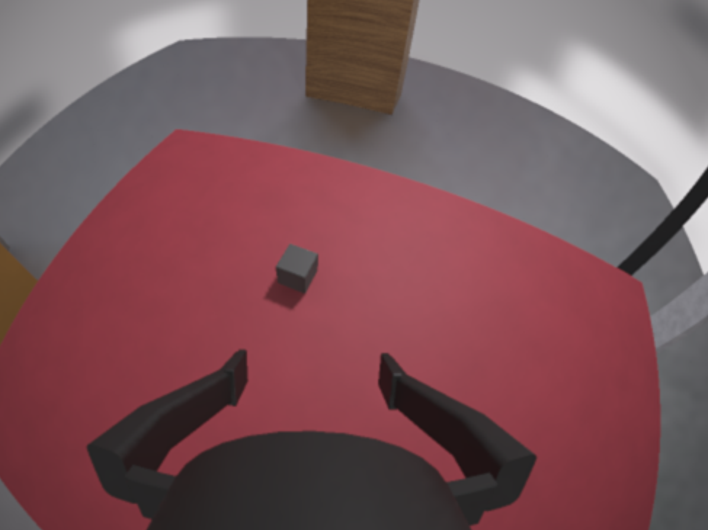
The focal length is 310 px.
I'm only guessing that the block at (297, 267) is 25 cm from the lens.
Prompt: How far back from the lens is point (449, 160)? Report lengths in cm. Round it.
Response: 214 cm

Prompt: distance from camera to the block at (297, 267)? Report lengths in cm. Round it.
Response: 29 cm

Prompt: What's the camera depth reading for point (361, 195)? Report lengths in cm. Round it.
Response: 41 cm

